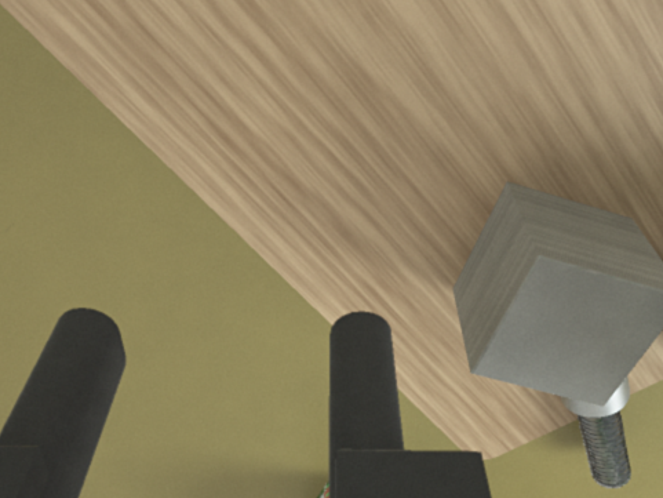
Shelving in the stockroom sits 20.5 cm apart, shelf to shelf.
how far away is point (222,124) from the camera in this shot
20.5 cm
